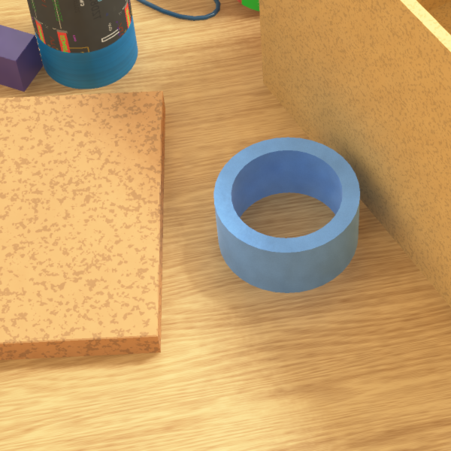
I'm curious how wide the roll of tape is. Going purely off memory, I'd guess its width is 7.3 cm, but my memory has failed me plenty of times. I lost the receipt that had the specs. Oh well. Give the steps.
Distance ≈ 85.6 cm
Edges: (216, 215), (358, 215)
Apparent size = 358 − 216 = 142 px
Focal length ≈ 1270 px
Physical size = distance × apparent size / focal length = 85.6 × 142 / 1270 = 9.6 cm
